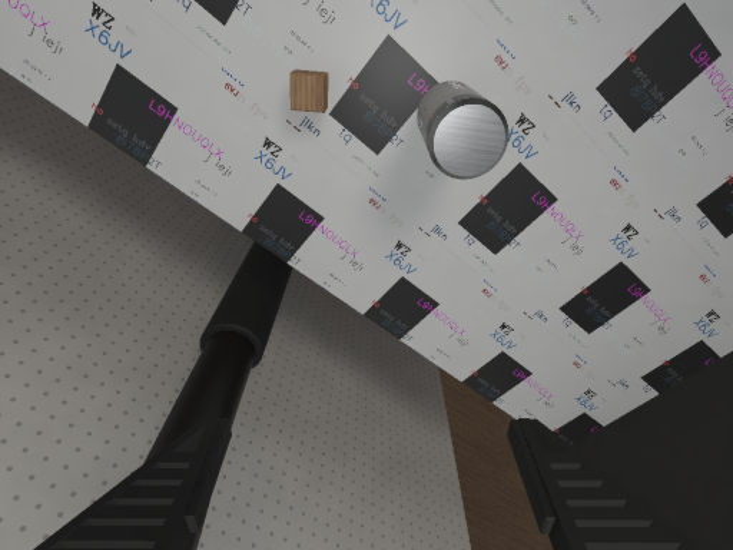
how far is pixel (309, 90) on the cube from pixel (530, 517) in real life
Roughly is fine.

My estimate is 255 centimetres.

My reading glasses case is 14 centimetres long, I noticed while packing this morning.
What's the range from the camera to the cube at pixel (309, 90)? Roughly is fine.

Roughly 41 centimetres from the viewpoint.

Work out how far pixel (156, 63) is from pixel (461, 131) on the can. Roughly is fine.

Somewhere around 32 centimetres.

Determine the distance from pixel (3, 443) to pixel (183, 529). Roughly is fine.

Around 50 centimetres.

